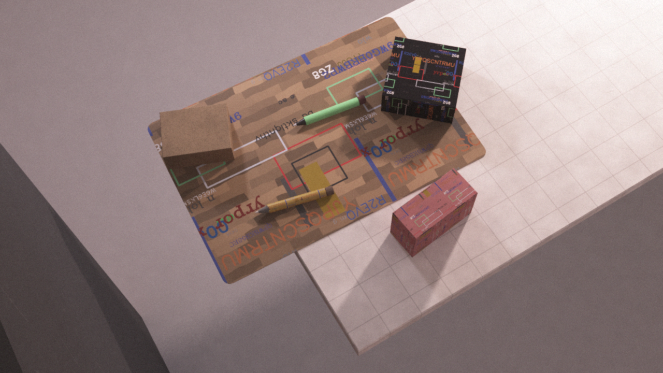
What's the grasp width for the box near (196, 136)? roughly 0.11 m
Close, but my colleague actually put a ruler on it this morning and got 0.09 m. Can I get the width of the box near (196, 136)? I'll go with the given 0.09 m.
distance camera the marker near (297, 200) That's 1.02 m.
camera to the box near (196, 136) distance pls 1.04 m.
